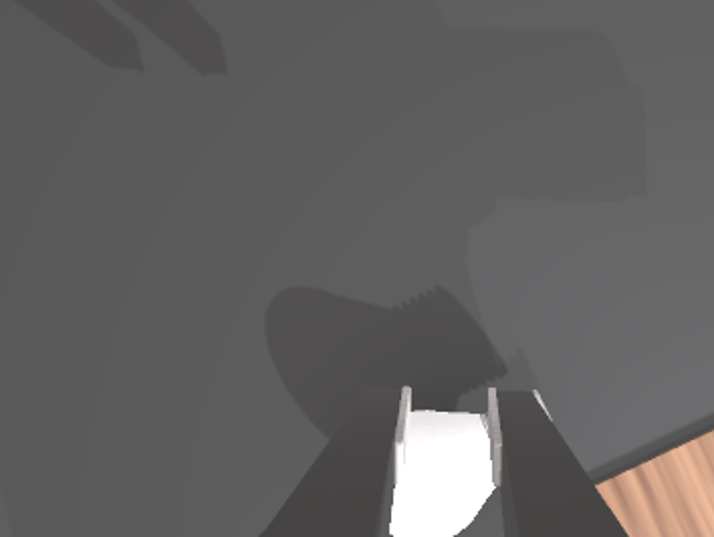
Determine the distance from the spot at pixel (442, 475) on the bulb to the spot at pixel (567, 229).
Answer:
Around 7 centimeters
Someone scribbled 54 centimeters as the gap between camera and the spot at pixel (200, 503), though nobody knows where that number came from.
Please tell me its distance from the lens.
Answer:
Around 20 centimeters
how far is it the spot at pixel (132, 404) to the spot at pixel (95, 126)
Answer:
Around 7 centimeters
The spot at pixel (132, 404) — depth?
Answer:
Around 20 centimeters
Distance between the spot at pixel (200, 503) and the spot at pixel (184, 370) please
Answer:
Around 3 centimeters
